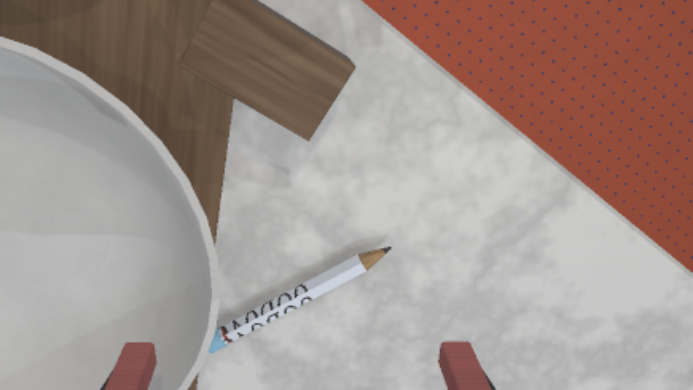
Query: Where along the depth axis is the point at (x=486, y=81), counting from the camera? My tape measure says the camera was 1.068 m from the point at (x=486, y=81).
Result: 1.068 m
